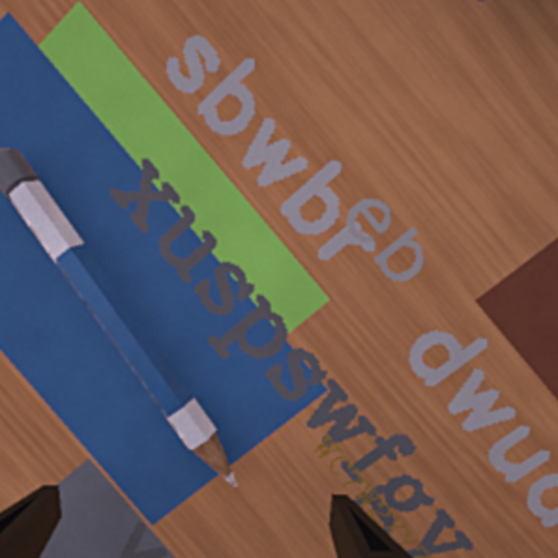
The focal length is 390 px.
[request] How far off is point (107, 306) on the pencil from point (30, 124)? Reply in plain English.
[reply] Going straight from point (107, 306) on the pencil to point (30, 124) covers 5 centimetres.
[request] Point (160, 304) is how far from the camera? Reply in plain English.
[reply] Seen from the camera, point (160, 304) lies at a depth of 9.3 centimetres.
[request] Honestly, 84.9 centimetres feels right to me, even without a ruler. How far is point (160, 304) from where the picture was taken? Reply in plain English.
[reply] The scene depth at point (160, 304) is 9.3 centimetres.
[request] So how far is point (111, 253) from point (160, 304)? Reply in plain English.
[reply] A straight line from point (111, 253) to point (160, 304) would be 1.7 centimetres long.
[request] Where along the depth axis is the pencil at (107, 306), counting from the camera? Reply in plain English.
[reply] In camera coordinates, the pencil at (107, 306) has a depth of 8.5 centimetres.
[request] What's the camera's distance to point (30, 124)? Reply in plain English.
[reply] In camera coordinates, point (30, 124) has a depth of 9.4 centimetres.
